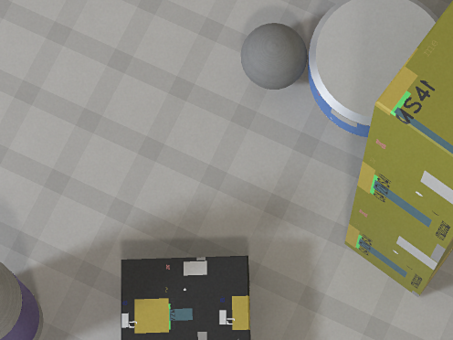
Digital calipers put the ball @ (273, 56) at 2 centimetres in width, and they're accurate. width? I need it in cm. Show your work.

Physical size = 2.0 cm (from the question)
There's nothing to calculate: the width is 2.0 cm.
